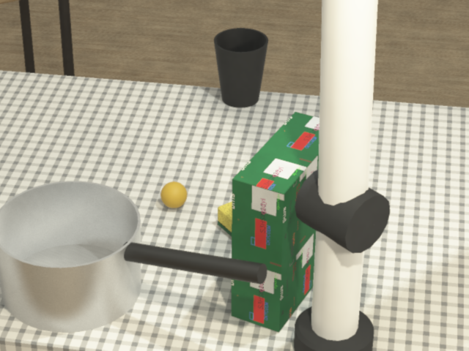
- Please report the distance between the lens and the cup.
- 177 cm
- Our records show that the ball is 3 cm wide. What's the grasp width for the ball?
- 3 cm
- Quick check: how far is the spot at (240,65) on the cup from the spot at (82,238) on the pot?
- 36 cm
